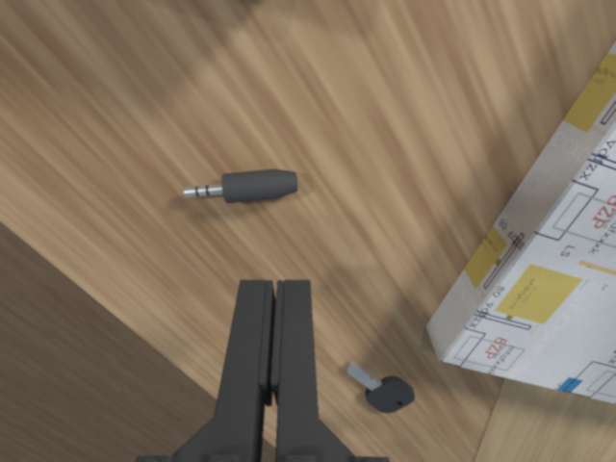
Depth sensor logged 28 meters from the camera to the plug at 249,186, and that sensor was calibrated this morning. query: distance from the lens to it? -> 28 meters can't be right. It looks like about 0.128 meters.
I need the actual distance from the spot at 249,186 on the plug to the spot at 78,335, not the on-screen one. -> 1.573 meters
